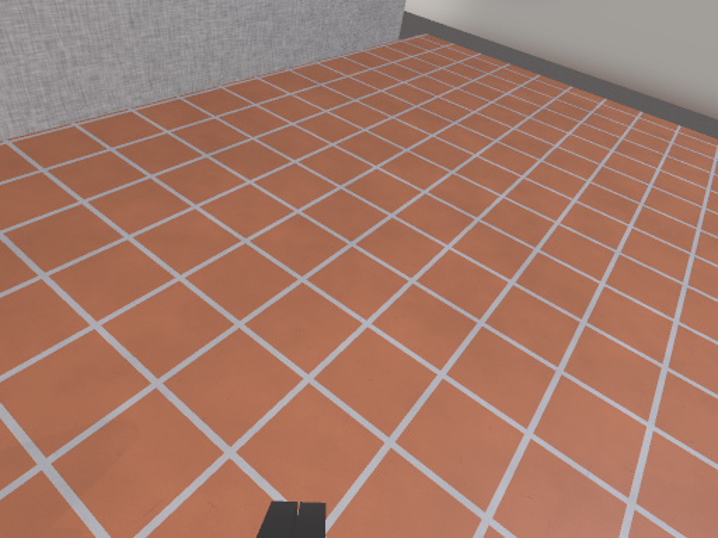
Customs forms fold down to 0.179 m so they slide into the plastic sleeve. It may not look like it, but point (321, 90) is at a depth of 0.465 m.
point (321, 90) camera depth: 0.465 m
